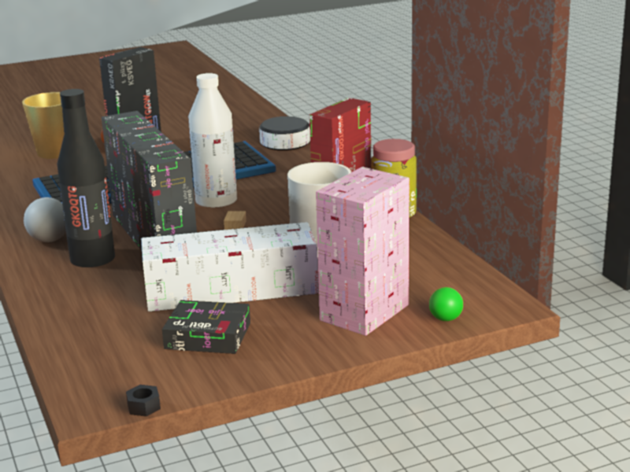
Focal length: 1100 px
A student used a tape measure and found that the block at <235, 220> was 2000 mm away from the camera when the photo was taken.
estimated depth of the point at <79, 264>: 1885 mm
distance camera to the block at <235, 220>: 2000 mm
